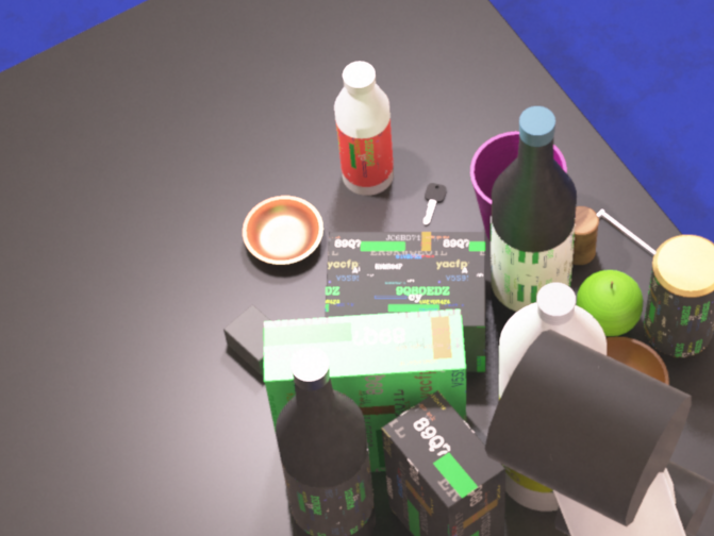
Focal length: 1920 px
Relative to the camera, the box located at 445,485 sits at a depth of 63.3 inches.
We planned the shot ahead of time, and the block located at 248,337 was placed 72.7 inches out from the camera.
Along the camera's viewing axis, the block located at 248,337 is 72.7 inches out.
